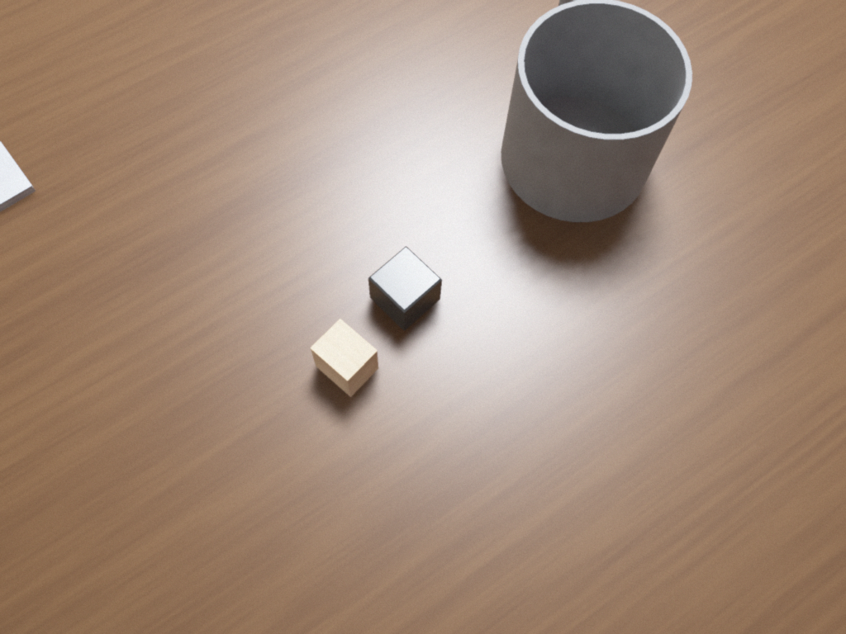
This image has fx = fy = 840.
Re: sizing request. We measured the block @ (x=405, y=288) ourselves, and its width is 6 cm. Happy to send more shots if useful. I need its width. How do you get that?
Real size ≈ 6.0 cm (your figure)
There's nothing to calculate: the width is 6.0 cm.
